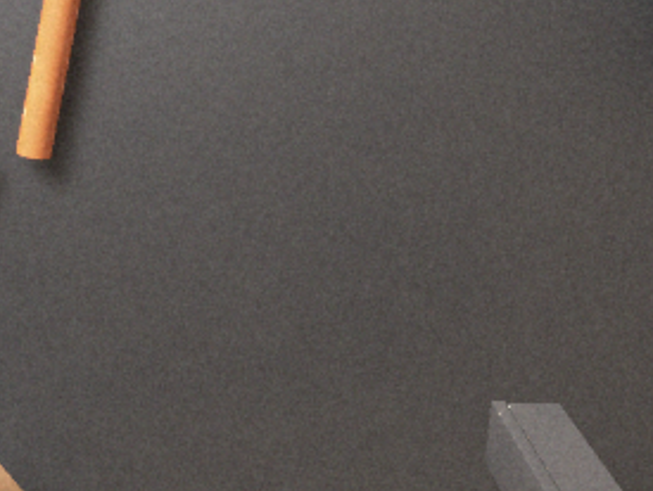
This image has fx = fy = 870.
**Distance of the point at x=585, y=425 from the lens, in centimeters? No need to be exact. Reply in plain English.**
Maybe 18 cm.

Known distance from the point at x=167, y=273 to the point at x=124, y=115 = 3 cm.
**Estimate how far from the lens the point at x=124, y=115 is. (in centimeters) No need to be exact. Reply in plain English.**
It's 15 cm away.

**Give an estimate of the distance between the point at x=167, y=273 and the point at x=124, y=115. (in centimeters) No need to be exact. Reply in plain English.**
Based on your figure, 3 cm.

